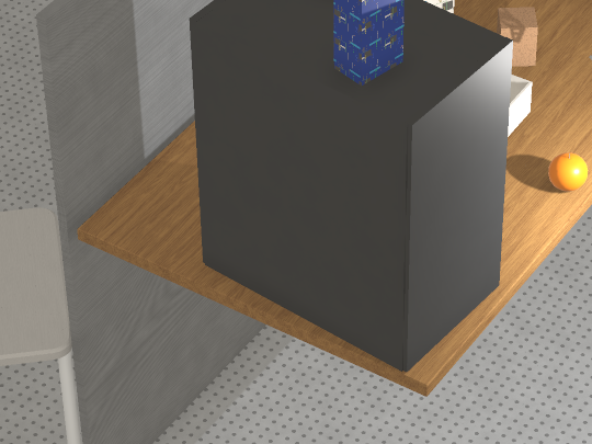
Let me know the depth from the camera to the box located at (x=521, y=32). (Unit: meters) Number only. 4.81
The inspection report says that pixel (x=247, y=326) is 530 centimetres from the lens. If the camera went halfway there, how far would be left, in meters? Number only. 2.65
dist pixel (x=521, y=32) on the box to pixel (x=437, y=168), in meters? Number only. 0.9
